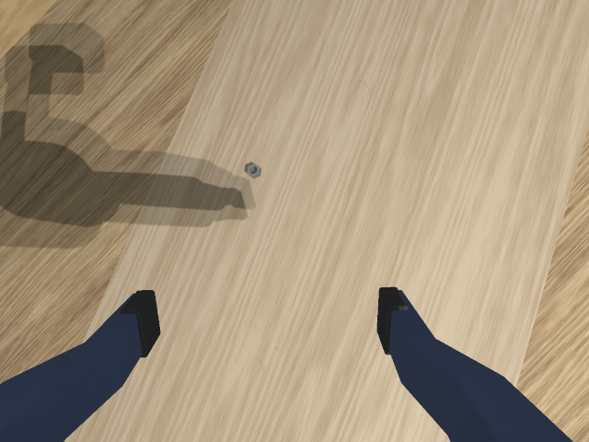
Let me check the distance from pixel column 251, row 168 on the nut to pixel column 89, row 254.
Around 6 inches
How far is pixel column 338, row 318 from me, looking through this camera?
Around 10 inches
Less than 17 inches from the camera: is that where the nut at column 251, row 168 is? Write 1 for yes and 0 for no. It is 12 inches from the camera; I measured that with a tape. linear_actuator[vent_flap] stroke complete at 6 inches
1
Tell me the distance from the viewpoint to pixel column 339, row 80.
Around 12 inches
